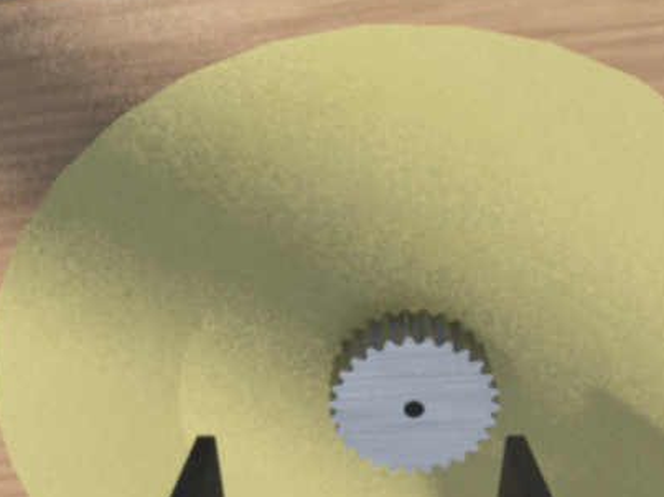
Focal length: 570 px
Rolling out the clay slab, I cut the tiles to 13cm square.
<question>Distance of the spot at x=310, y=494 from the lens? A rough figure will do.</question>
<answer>22cm</answer>
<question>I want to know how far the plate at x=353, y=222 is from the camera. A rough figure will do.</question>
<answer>17cm</answer>
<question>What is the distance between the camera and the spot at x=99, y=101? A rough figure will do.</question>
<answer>17cm</answer>
